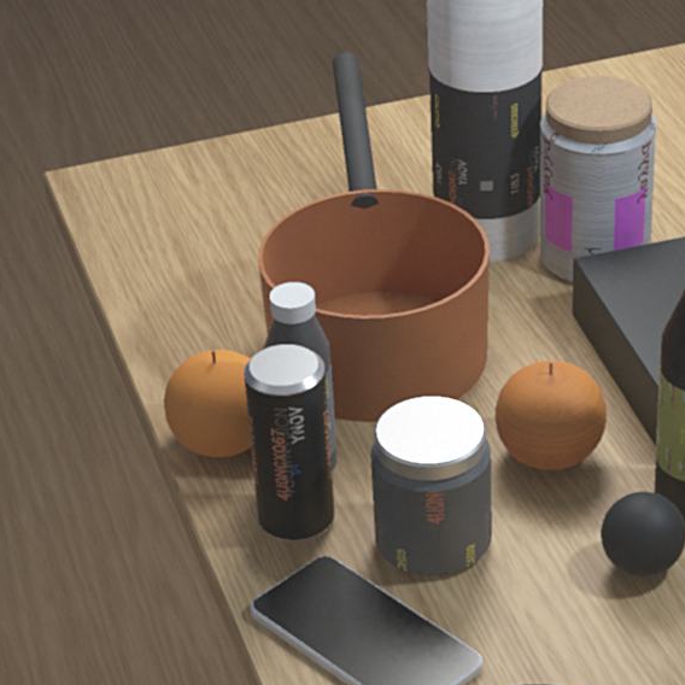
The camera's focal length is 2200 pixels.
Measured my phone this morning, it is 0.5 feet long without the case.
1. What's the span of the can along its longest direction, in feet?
0.5
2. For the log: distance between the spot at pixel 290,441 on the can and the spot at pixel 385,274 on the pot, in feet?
1
